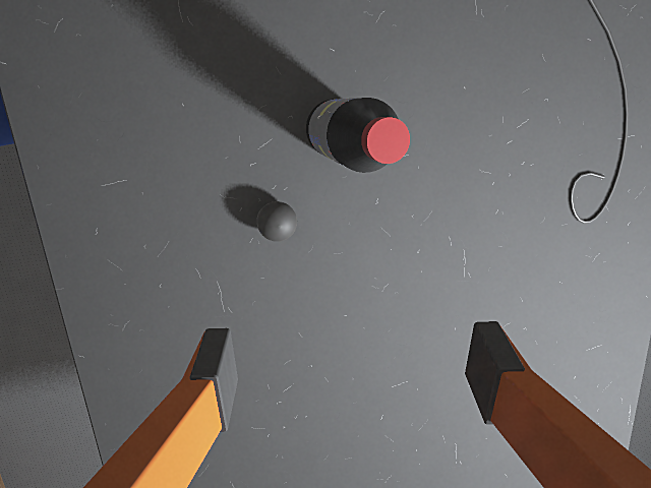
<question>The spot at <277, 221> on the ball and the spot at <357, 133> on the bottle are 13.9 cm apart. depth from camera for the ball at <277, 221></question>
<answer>approx. 41.5 cm</answer>
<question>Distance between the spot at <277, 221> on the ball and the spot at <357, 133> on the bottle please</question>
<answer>13.9 cm</answer>
